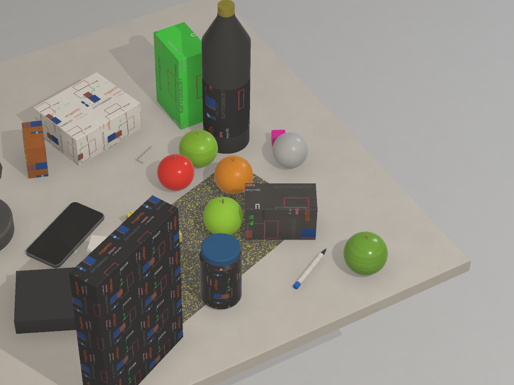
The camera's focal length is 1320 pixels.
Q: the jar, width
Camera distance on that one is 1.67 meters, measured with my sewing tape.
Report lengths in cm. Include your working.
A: Distance from the camera ≈ 167.0 cm (as stated)
Edge pixels: (199, 271), (241, 271)
Span in the image = 241 - 199 = 42 px
True span = distance from the camera * span in the image / focal length = 167.0 * 42 / 1320 = 5.3 cm
